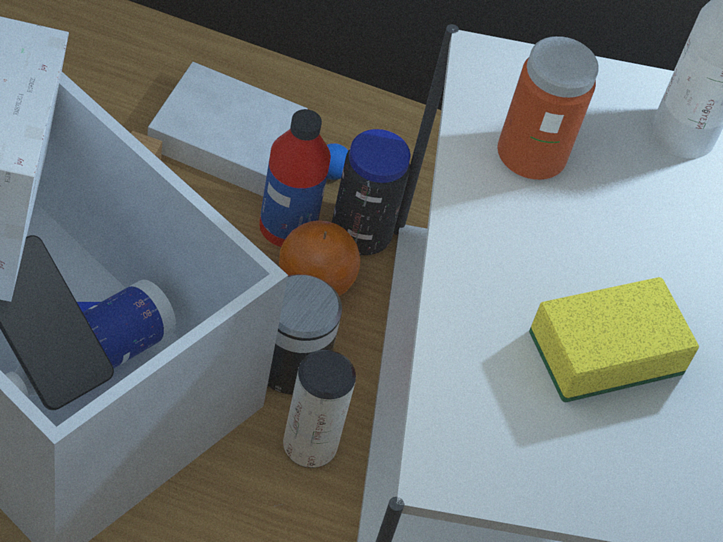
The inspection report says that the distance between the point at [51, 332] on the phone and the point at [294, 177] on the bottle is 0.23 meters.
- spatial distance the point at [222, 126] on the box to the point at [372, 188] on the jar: 0.16 meters
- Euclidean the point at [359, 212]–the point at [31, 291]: 0.28 meters
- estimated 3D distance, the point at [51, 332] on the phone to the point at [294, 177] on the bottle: 0.23 meters
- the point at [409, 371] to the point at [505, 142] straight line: 0.25 meters
